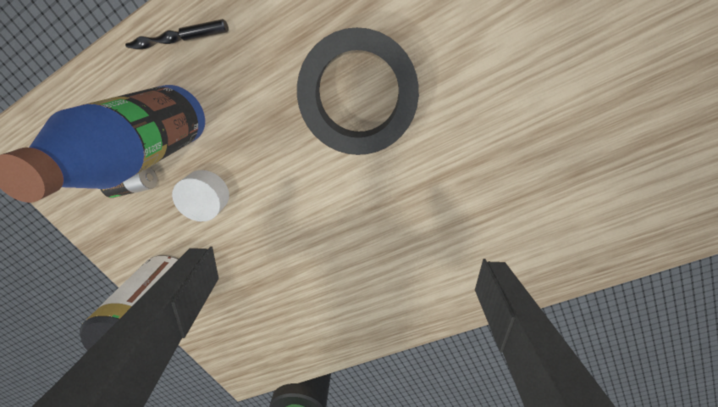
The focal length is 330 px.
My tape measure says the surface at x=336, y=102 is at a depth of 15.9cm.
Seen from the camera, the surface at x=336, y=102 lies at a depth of 15.9cm.
